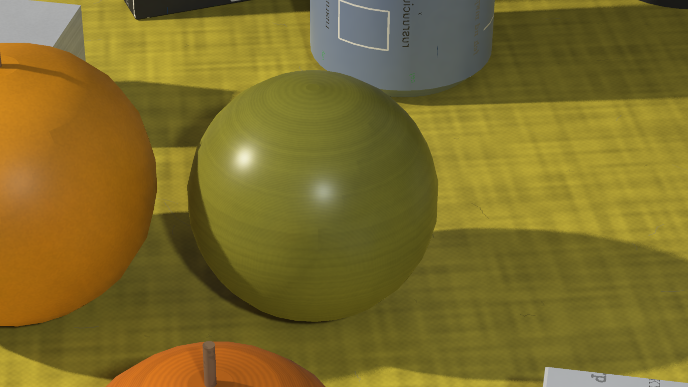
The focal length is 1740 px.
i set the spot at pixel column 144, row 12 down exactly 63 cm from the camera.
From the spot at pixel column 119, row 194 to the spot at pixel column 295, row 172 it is 5 cm.
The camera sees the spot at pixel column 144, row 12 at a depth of 63 cm.
